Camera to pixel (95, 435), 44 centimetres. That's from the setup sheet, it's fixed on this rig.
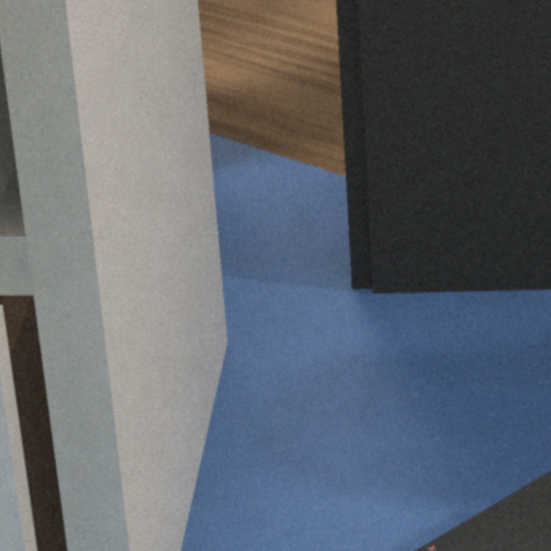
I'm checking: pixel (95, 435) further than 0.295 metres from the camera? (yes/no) Yes
